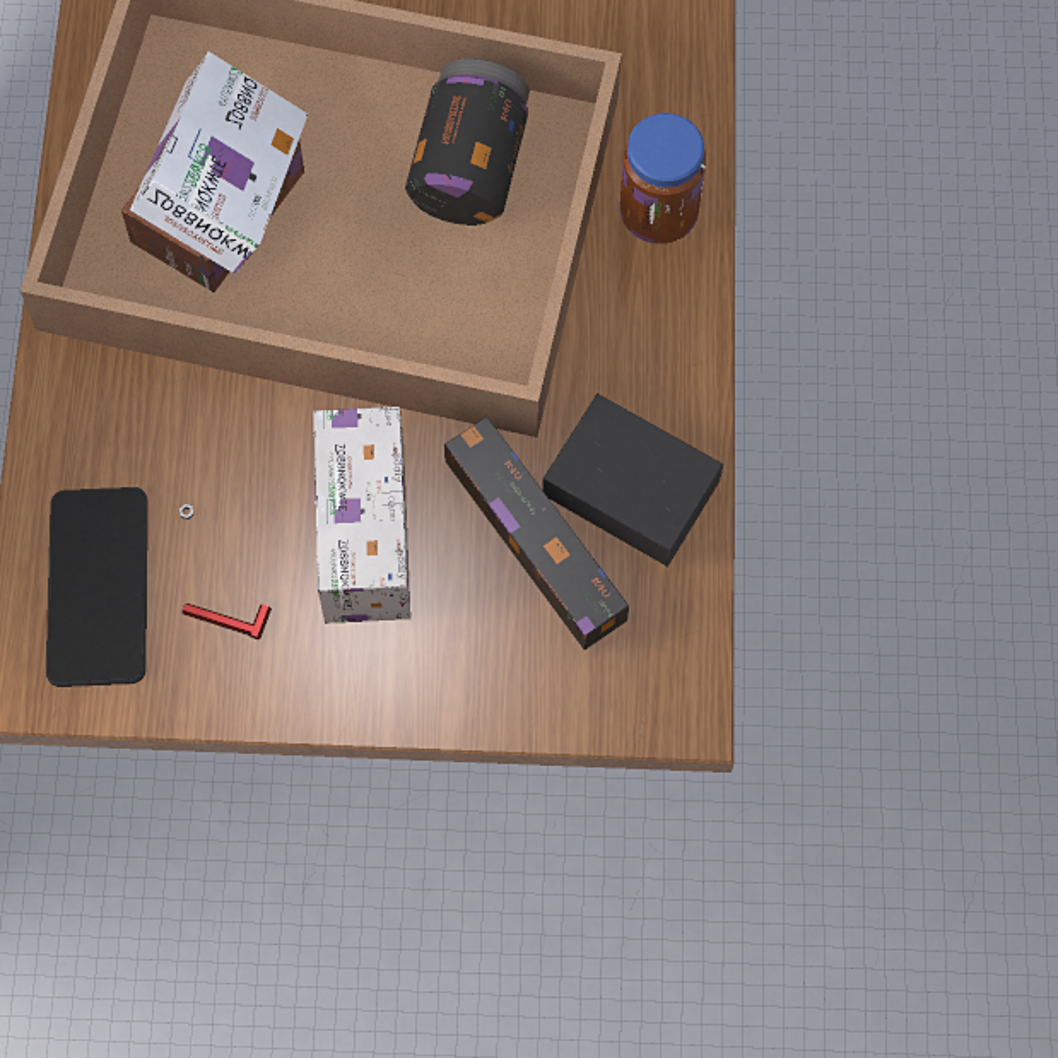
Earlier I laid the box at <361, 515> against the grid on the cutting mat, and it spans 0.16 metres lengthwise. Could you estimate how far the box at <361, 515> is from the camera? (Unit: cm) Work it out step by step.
Actual span = 16.0 cm (given)
Endpoints: (356, 408), (365, 622)
Span in pixels = √((365 - 356)² + (622 - 408)²) = 214 px
Focal length ≈ 2730 px
Depth = focal length × actual span / span in pixels = 2730 × 16.0 / 214 = 204.1 cm
